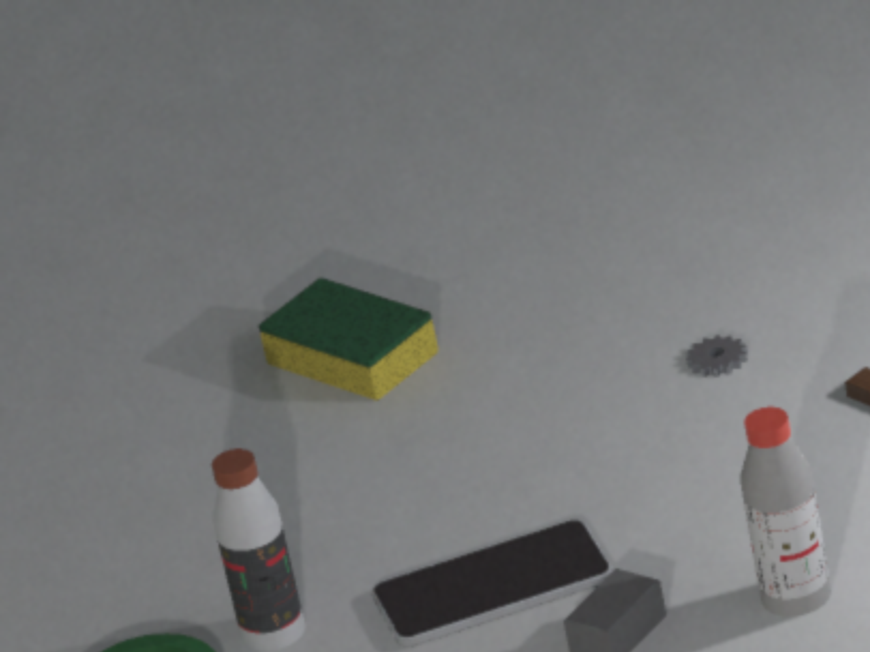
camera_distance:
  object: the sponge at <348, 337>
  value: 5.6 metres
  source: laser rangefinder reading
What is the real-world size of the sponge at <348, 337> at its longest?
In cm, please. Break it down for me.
Depth ≈ 560.0 cm (as stated)
Opposite edges: (275, 313), (423, 363)
Apparent span = √((423 − 275)² + (363 − 313)²) = 156 px
Focal length ≈ 5690 px
Actual span = depth × apparent span / focal length = 560.0 × 156 / 5690 = 15.4 cm
